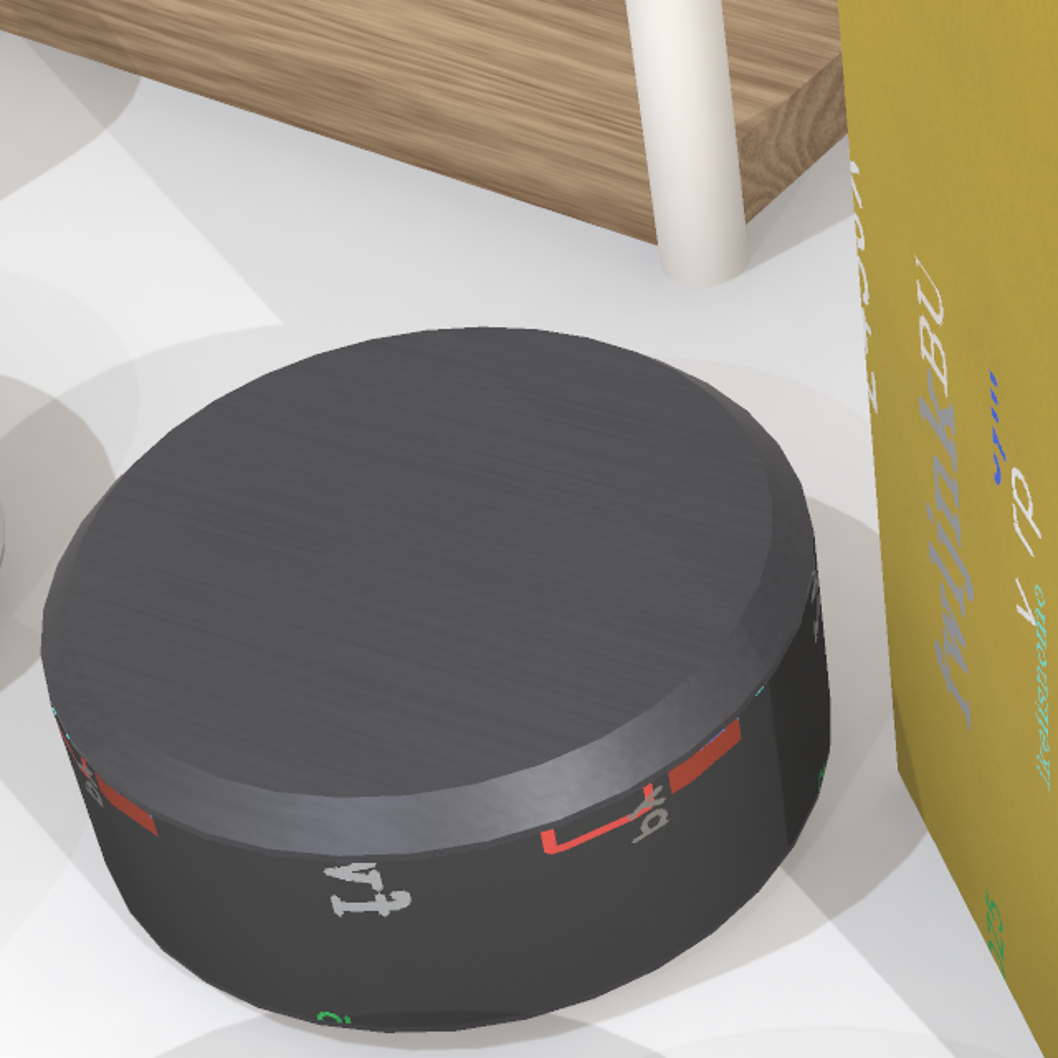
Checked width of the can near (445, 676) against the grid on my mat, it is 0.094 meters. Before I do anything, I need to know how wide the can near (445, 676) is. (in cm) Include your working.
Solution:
Real size = 9.4 cm (your figure)
No estimate is needed, so the answer is 9.4 cm.
